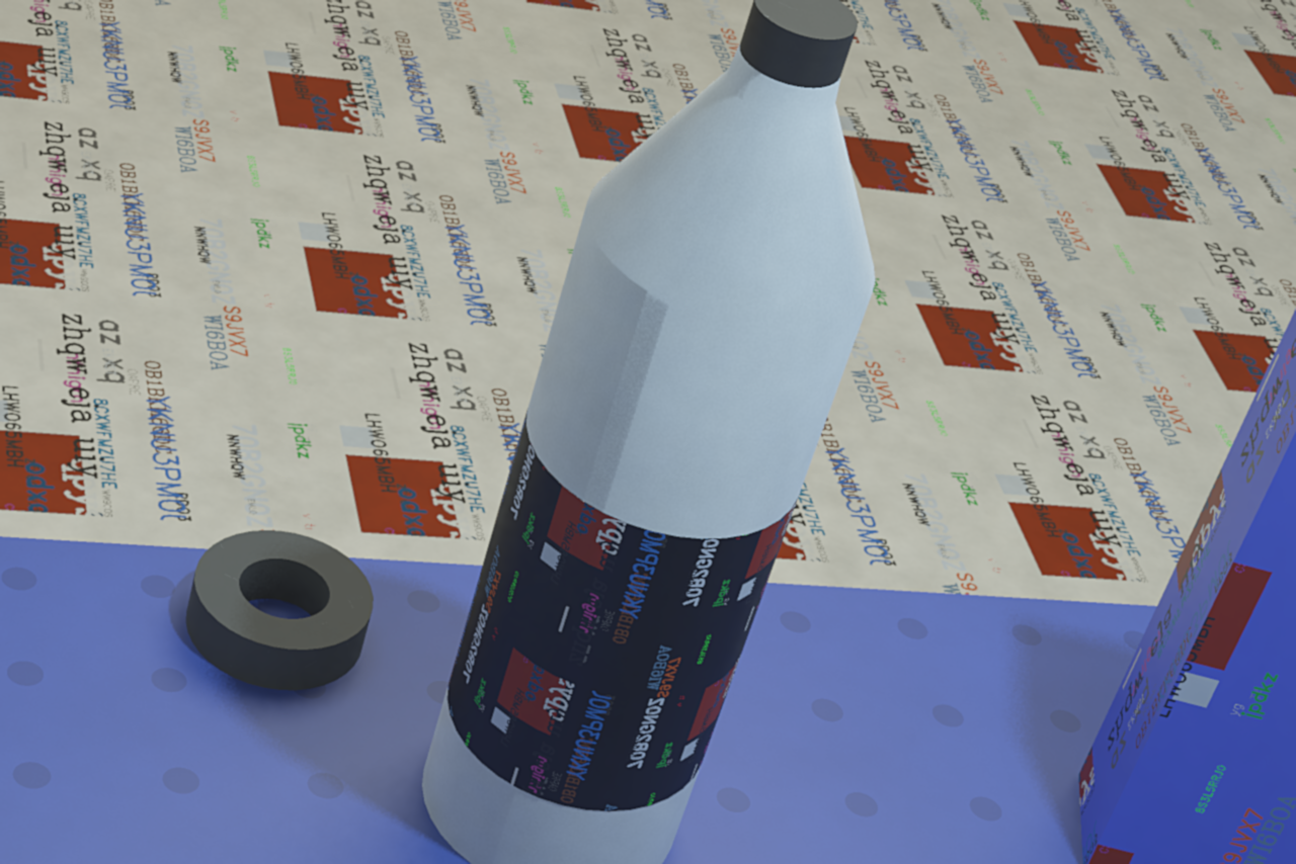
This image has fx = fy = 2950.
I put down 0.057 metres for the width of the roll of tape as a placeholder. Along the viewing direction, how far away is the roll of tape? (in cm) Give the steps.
True size ≈ 6.1 cm
Endpoints: (191, 588), (365, 631)
Size in the image = √((365 − 191)² + (631 − 588)²) = 179 px
Distance = focal length × true size ÷ size in the image = 2950 × 6.1 ÷ 179 = 100.5 cm
